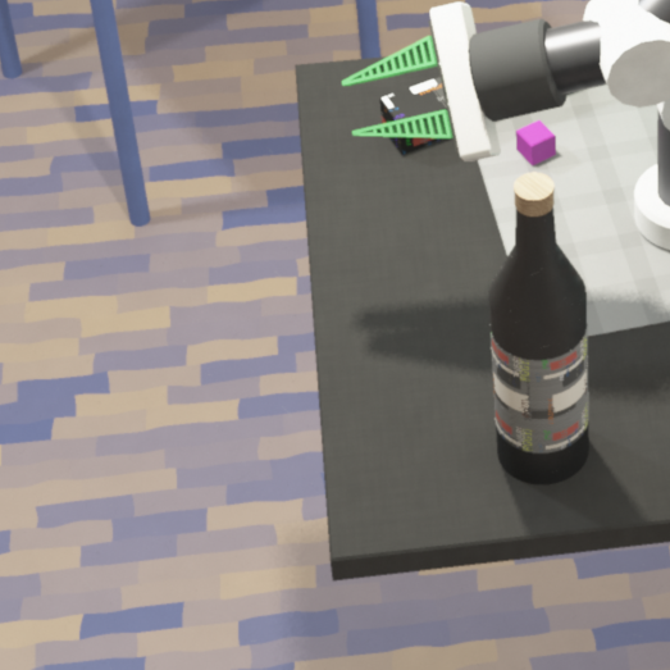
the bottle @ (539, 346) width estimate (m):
0.07
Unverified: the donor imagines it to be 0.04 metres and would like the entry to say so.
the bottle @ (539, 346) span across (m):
0.07
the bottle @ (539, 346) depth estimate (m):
2.03
